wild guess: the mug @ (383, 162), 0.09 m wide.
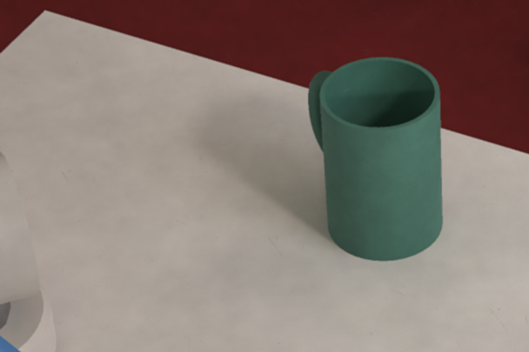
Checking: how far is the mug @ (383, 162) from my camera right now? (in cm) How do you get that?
Real size ≈ 7.4 cm
Endpoints: (324, 160), (441, 158)
Size in pixels = √((441 - 324)² + (160 - 158)²) = 117 px
Focal length ≈ 2580 px
Distance from the camera = focal length · real size / size in pixels = 2580 · 7.4 / 117 = 163.2 cm
